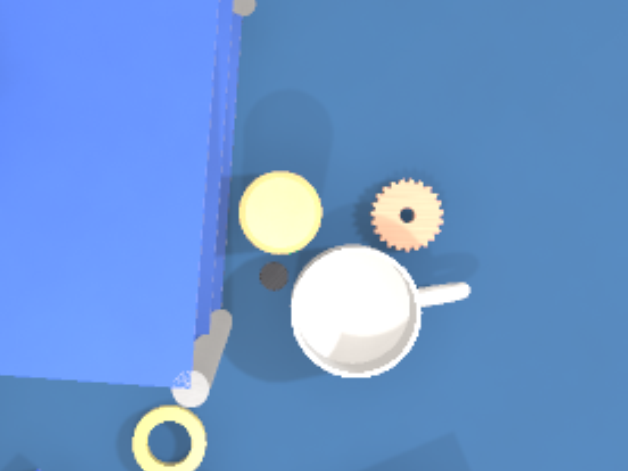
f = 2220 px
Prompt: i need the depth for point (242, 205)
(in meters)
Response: 1.42 m.

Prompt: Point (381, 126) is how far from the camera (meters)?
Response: 1.55 m.

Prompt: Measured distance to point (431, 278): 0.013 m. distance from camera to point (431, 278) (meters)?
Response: I think there's been a mix-up: it looks like 1.55 m, not 0.013 m.

